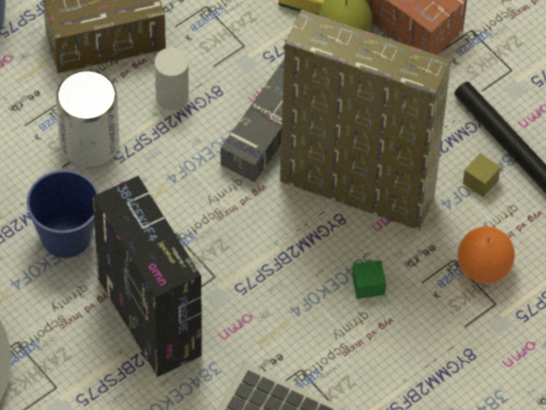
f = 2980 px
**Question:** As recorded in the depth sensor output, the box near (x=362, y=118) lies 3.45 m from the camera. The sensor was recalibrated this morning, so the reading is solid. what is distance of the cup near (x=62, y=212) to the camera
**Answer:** 3.6 m

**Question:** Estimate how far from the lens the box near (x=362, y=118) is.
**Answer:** 3.45 m

